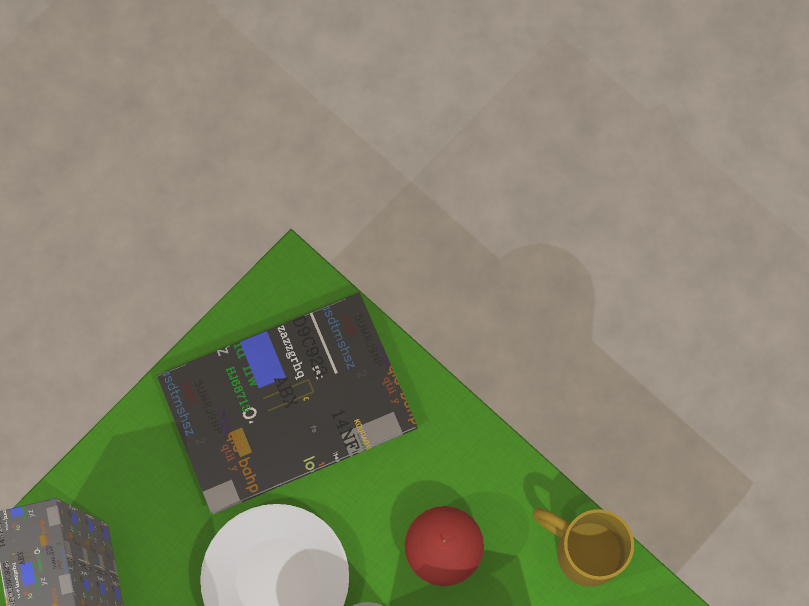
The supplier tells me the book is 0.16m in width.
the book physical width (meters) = 0.16
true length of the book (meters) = 0.23
